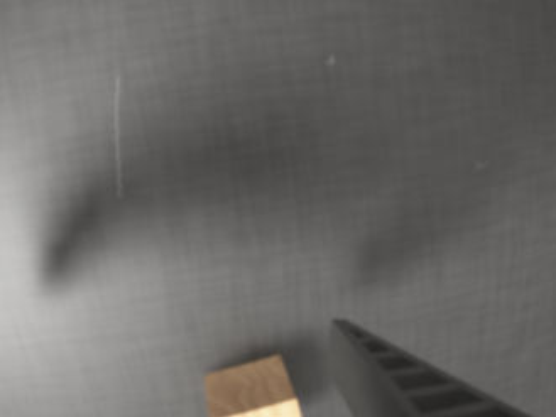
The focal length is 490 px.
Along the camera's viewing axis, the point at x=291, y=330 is 6in out.
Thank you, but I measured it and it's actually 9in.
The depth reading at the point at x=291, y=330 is 9in.
